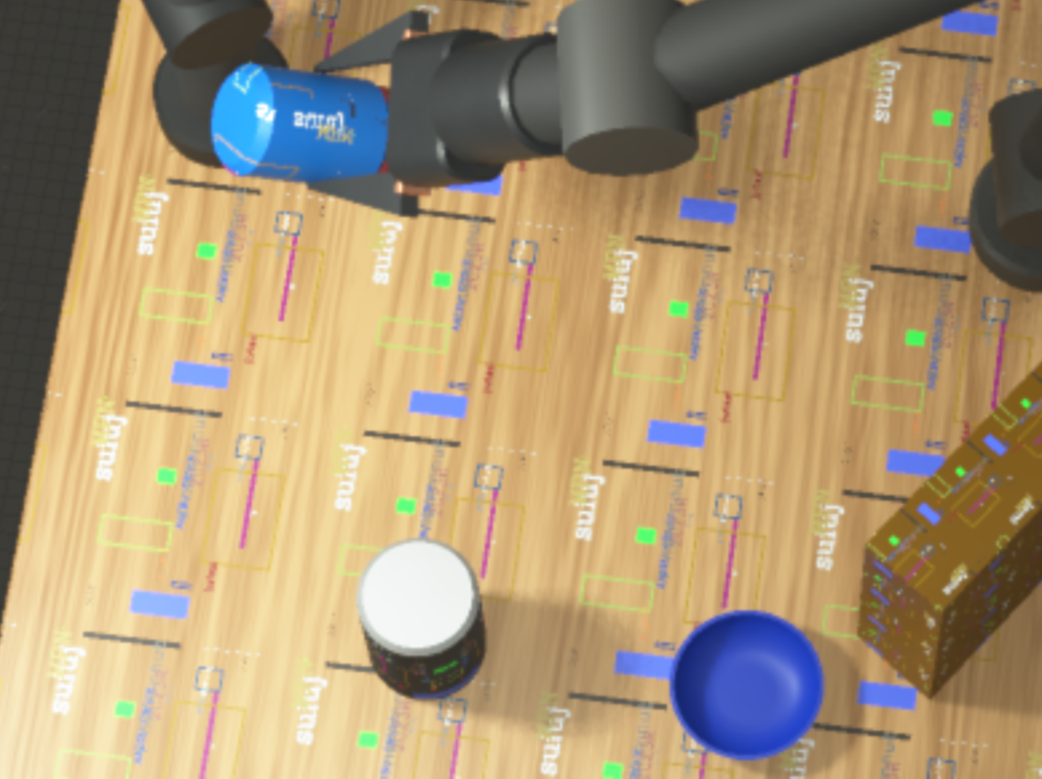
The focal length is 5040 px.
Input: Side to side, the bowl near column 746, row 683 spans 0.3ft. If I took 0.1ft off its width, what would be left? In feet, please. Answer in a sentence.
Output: That would be 0.2ft.
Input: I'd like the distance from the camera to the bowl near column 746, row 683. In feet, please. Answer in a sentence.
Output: The camera depth at the bowl near column 746, row 683 is 9.9ft.
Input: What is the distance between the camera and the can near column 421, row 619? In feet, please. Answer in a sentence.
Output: In camera coordinates, the can near column 421, row 619 has a depth of 9.6ft.
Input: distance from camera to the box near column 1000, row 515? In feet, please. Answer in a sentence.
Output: The depth of the box near column 1000, row 515 is 9.4ft.
